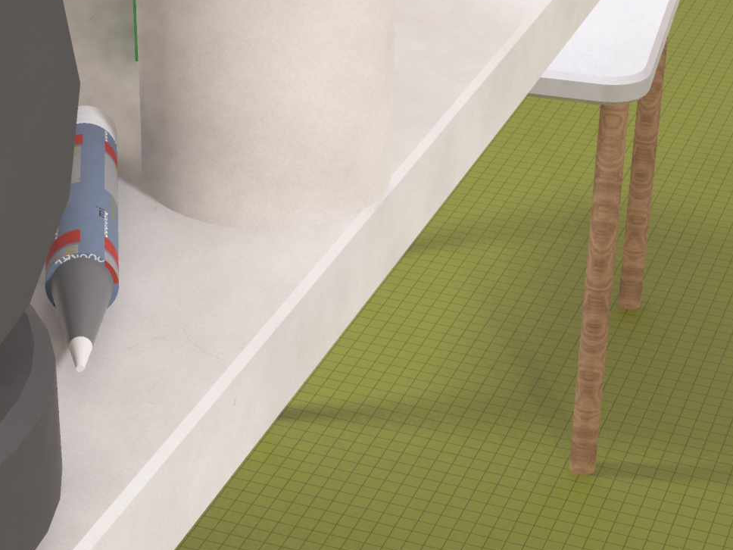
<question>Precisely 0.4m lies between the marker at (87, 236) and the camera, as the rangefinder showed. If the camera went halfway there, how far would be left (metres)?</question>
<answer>0.2m.</answer>
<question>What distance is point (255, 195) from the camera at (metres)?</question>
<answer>0.434m.</answer>
